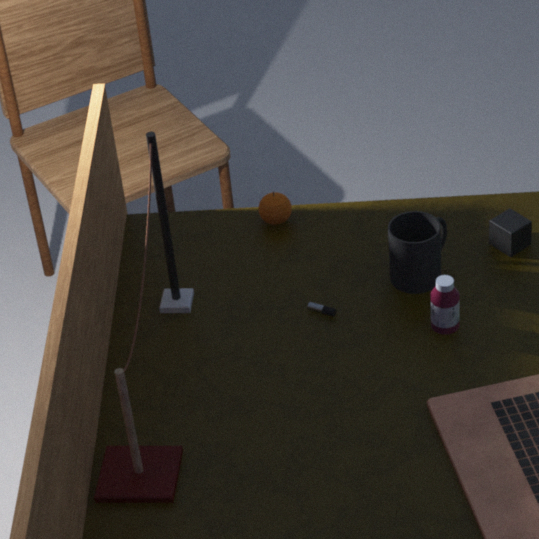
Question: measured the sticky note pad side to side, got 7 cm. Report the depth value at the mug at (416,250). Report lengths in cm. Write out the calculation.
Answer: Real size ≈ 8.9 cm
Edge pixels: (389, 252), (440, 252)
Apparent size = 440 − 389 = 51 px
Focal length ≈ 1510 px
Distance from the camera = focal length × real size / apparent size = 1510 × 8.9 / 51 = 263.5 cm
